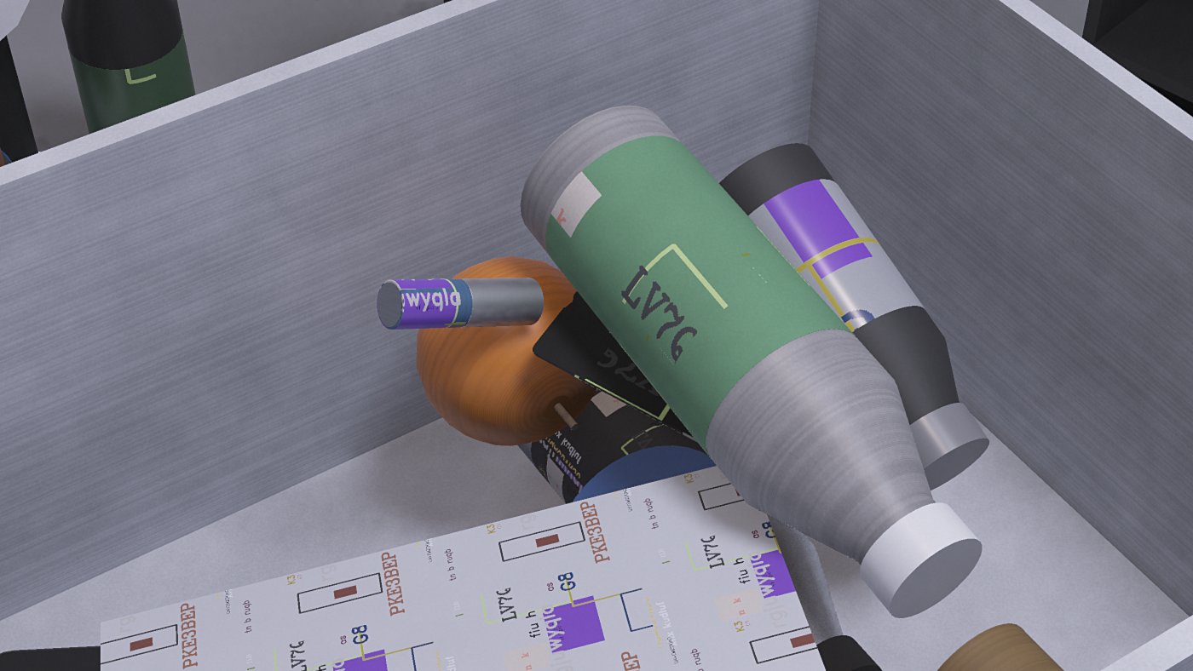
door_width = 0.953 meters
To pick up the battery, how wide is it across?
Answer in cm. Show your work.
Depth ≈ 57.2 cm
Edge pixels: (459, 278), (460, 327)
Span in the image = √((460 - 459)² + (327 - 278)²) = 49 px
Focal length ≈ 1970 px
Physical span = depth × span in the image / focal length = 57.2 × 49 / 1970 = 1.4 cm
